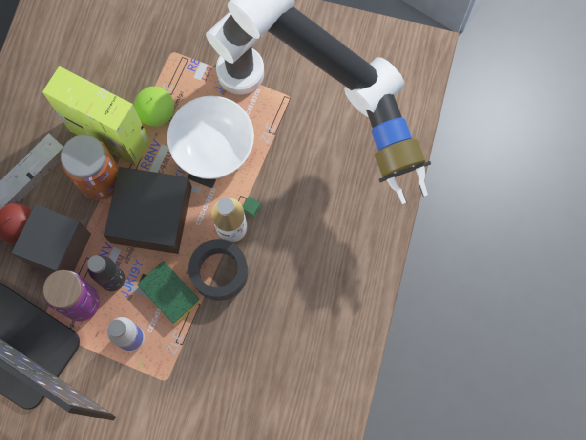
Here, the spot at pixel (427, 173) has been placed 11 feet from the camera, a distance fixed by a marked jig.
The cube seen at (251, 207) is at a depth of 7.8 feet.
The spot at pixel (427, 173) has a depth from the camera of 11 feet.
